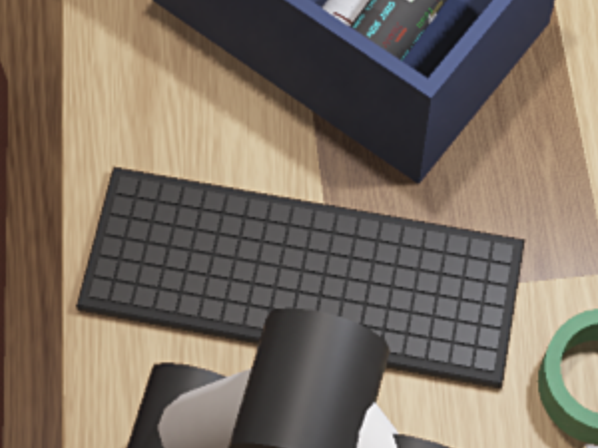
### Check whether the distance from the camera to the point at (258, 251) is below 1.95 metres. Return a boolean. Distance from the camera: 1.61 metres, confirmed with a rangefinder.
true

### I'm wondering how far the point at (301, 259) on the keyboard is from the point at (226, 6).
0.26 metres

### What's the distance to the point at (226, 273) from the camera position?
That's 1.6 metres.

